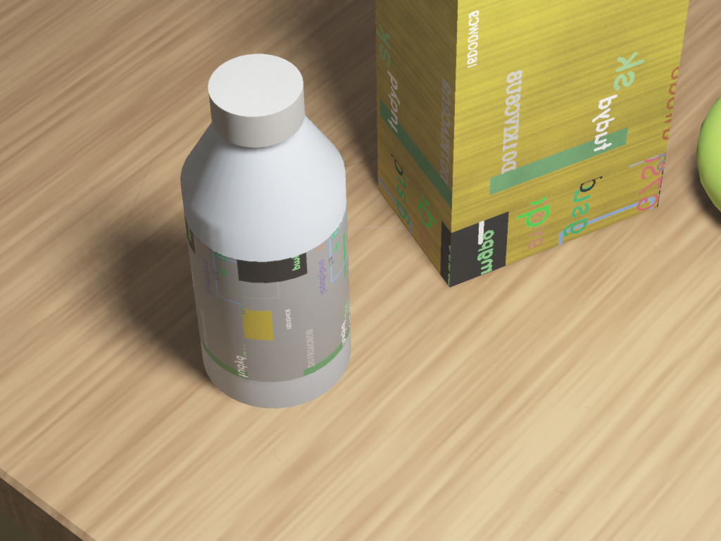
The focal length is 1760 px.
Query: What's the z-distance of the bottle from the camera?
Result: about 56.6 cm
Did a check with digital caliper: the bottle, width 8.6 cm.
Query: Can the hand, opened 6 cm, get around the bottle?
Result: no
